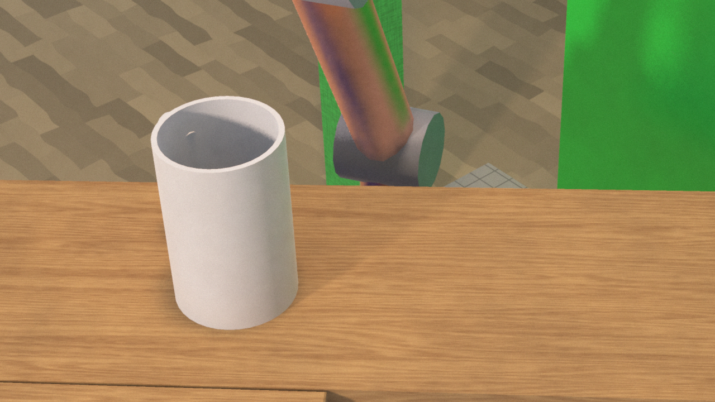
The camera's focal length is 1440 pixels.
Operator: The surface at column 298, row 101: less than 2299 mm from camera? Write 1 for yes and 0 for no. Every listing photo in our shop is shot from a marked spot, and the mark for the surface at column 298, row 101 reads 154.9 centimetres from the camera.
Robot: 1
